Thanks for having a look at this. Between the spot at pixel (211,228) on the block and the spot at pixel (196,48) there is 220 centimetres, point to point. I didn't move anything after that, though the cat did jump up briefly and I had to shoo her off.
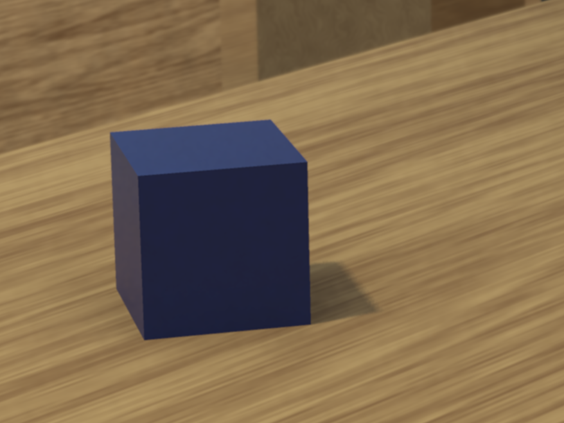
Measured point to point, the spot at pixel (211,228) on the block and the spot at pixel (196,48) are 220 centimetres apart.
